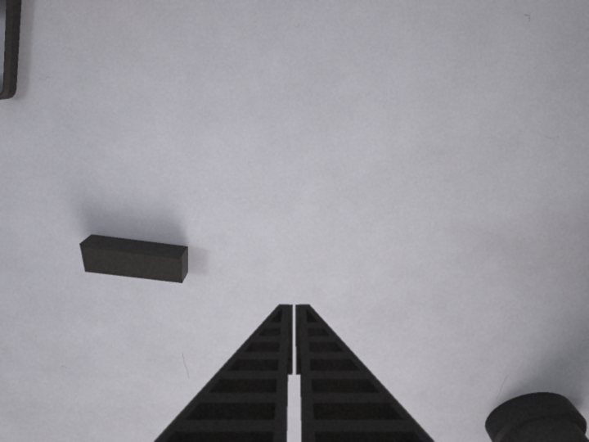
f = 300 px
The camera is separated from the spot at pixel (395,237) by 221 millimeters.
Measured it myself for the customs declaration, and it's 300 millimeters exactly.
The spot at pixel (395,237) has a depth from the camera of 300 millimeters.
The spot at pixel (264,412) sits 97 millimeters from the camera.
